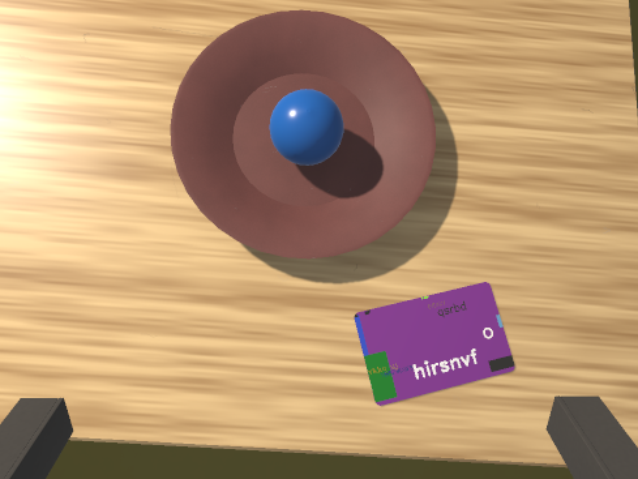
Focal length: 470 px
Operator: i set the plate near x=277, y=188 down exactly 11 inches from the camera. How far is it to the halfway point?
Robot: 5.5 inches.
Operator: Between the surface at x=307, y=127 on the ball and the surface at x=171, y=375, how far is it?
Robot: 6 inches.
